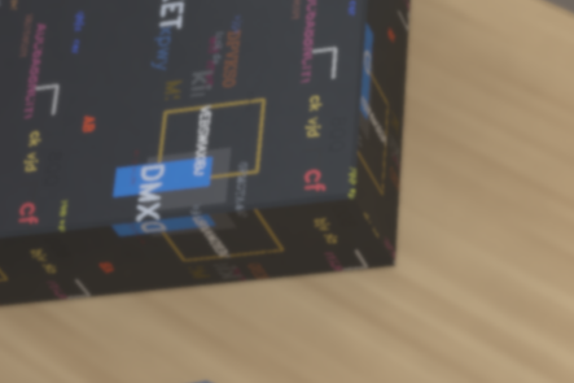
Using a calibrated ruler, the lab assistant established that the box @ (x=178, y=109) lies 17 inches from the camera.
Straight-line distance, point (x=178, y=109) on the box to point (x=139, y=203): 0.8 inches.
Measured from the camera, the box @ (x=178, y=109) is 17 inches away.
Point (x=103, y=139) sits 17.1 inches from the camera.
